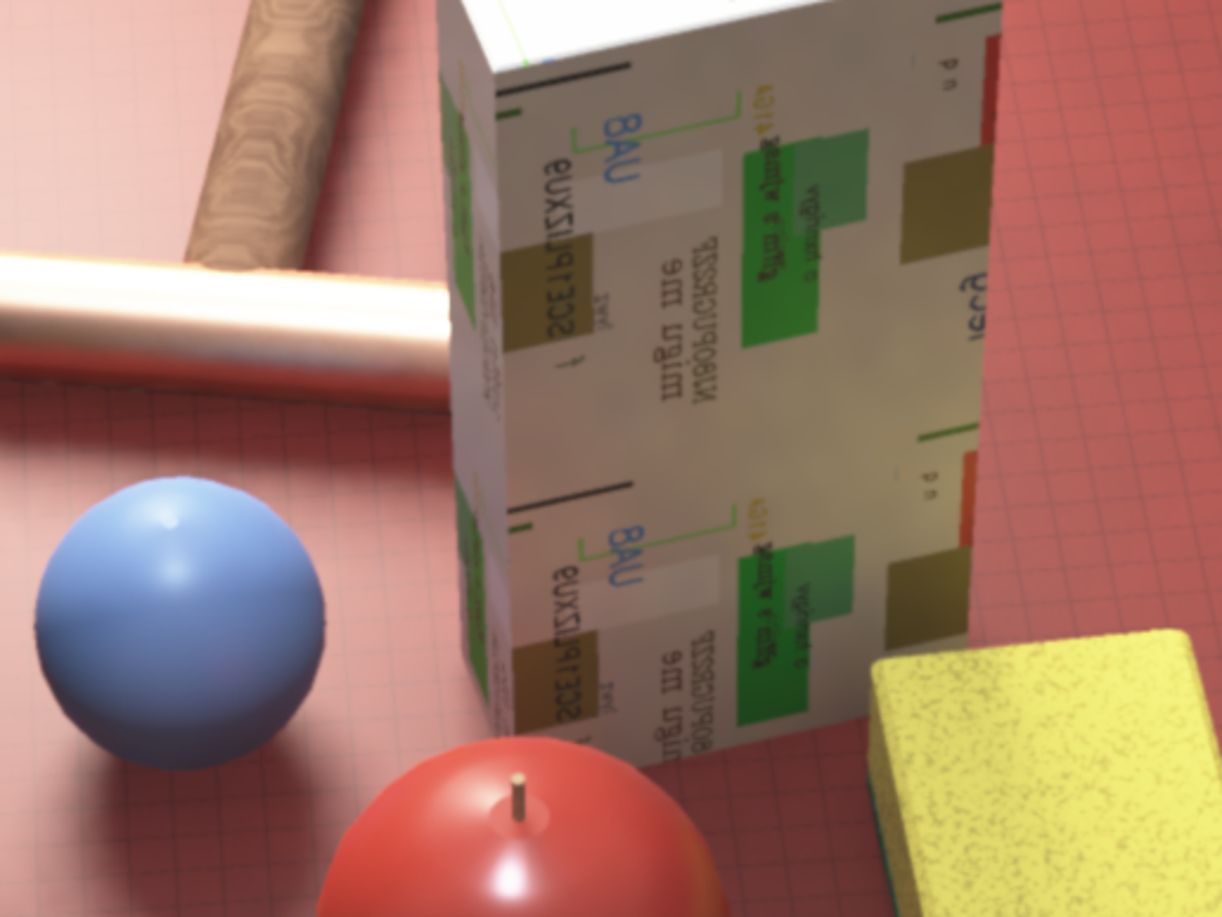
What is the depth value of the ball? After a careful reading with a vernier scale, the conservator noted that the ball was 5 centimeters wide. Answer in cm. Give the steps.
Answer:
Physical size ≈ 5.0 cm (given)
Endpoints: (34, 624), (325, 624)
Size in pixels = 325 - 34 = 291 px
Focal length ≈ 5830 px
Distance from the camera = focal length × physical size / size in pixels = 5830 × 5.0 / 291 = 100.2 cm
